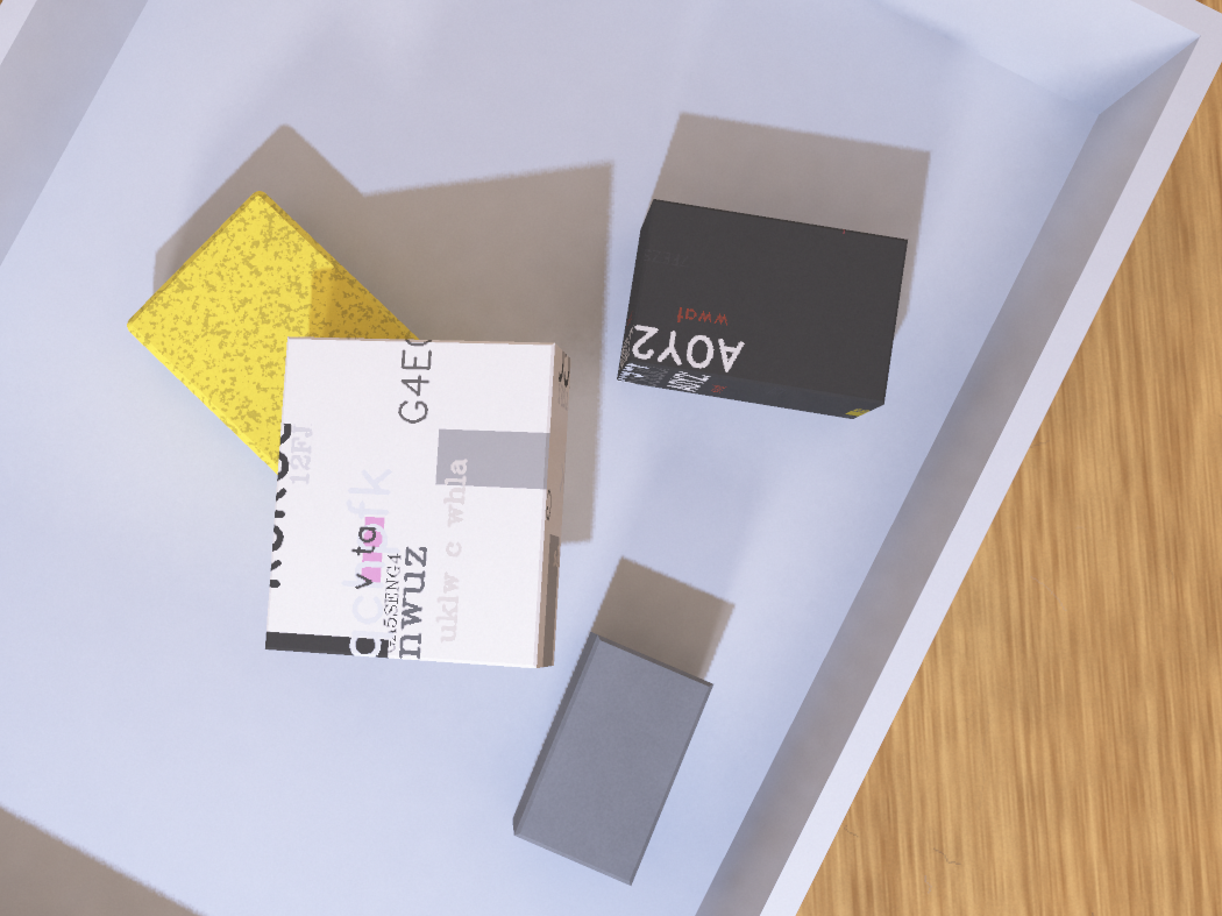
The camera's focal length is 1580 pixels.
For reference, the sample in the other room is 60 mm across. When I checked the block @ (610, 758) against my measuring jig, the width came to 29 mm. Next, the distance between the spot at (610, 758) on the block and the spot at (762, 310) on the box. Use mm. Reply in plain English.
104 mm

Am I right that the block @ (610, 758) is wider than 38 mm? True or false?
false

